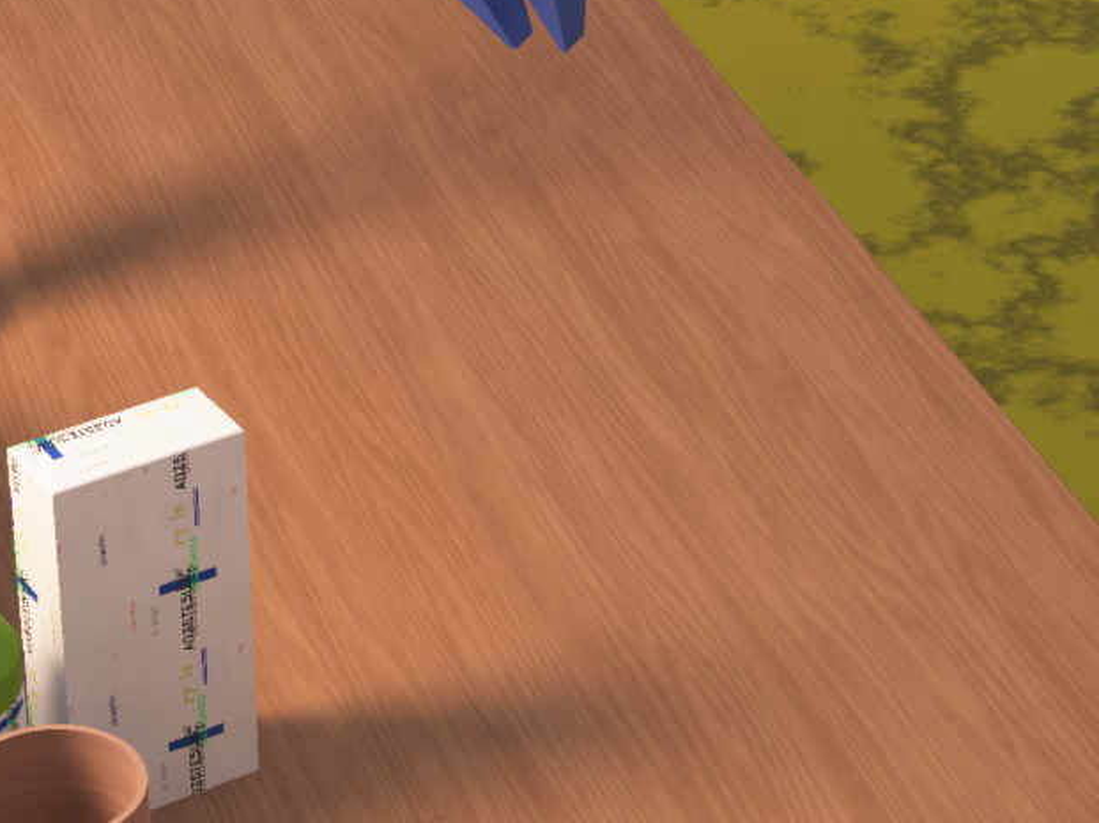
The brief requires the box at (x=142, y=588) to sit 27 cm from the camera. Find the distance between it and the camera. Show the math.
Actual span ~ 9.2 cm
Endpoints: (20, 611), (249, 592)
Span in pixels = sqrt((249 - 20)**2 + (611 - 592)**2) = 230 px
Focal length ~ 3910 px
Distance = focal length * actual span / span in pixels = 3910 * 9.2 / 230 = 156.4 cm
